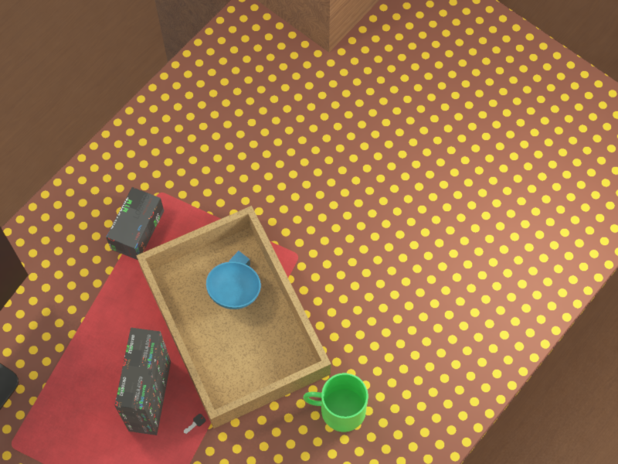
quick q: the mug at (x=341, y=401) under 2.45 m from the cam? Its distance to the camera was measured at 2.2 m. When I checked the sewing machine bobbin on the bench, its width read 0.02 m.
Yes
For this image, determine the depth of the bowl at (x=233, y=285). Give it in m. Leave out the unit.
2.26
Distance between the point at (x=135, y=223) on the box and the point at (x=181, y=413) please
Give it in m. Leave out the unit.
0.35
